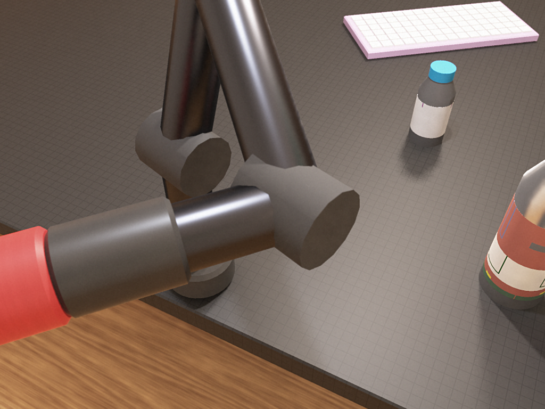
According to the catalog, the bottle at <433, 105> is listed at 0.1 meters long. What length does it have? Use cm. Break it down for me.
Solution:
Physical size = 10.0 cm, as given
No estimate is needed, so the answer is 10.0 cm.
